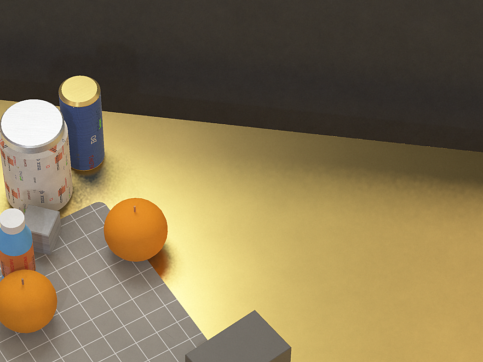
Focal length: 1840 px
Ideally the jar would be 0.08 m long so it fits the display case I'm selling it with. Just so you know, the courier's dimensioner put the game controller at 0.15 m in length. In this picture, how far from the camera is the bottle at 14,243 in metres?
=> 2.22 m.
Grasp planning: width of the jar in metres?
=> 0.09 m.
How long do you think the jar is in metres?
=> 0.14 m.
